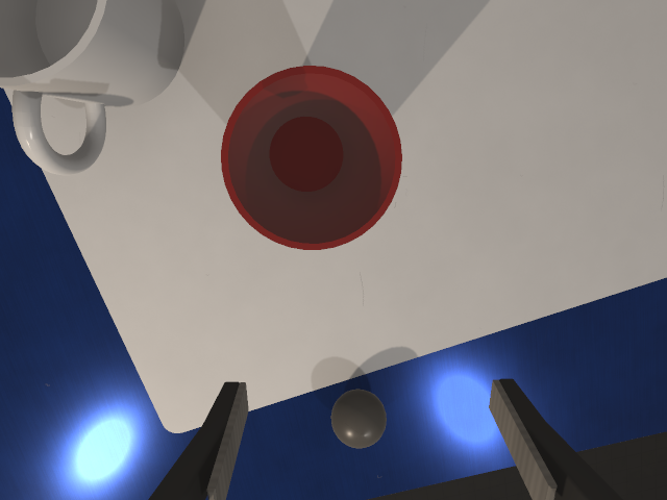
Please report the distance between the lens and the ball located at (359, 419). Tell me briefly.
30cm from the camera.
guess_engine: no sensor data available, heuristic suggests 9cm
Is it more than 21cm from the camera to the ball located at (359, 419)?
Yep
